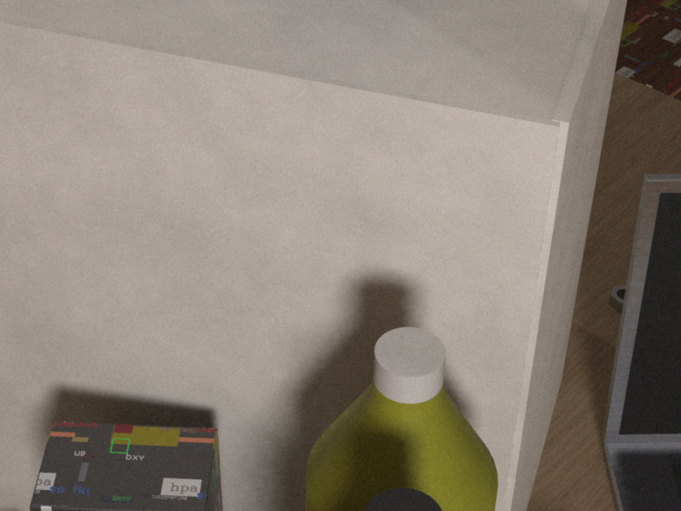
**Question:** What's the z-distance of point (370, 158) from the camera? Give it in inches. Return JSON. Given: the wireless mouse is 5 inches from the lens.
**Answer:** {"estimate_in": 24.3}

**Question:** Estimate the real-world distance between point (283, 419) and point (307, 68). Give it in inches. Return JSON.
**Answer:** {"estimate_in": 8.8}

